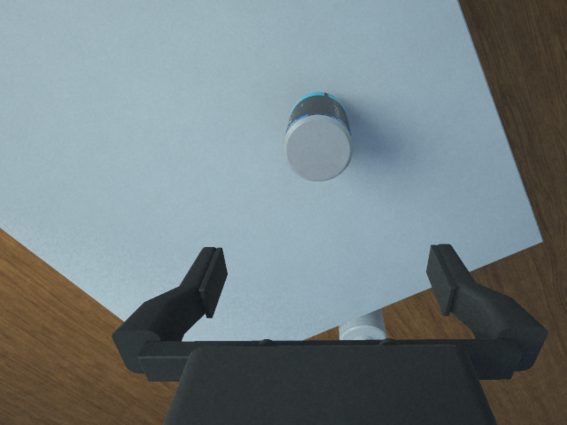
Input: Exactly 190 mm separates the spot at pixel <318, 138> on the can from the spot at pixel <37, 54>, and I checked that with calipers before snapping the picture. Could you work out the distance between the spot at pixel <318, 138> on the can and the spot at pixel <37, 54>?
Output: 190 mm.
